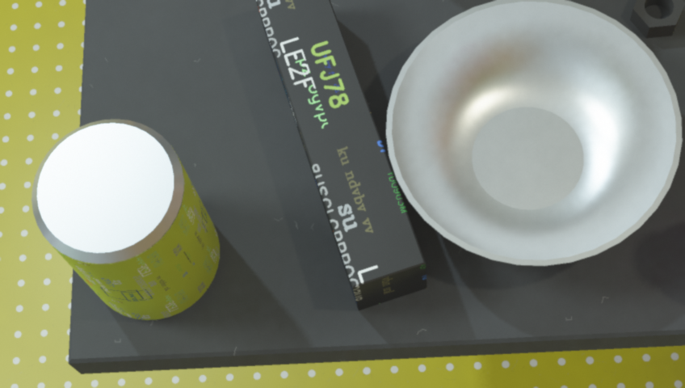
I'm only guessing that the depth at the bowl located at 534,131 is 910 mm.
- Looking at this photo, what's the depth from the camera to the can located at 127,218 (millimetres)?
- 595 mm
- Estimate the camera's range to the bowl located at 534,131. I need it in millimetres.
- 709 mm
